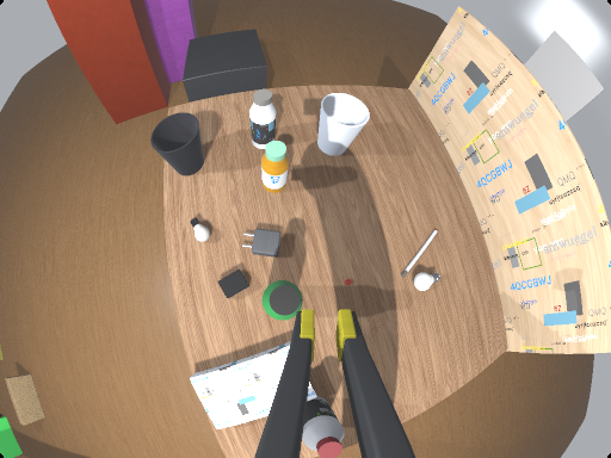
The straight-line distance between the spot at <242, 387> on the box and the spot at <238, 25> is 290.1 cm.
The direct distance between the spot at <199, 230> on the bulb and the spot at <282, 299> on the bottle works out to 20.4 cm.
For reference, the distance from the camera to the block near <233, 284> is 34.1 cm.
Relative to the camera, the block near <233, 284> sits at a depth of 34.1 cm.
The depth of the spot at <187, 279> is 34.9 cm.
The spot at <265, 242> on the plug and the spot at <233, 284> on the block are 8.2 cm apart.
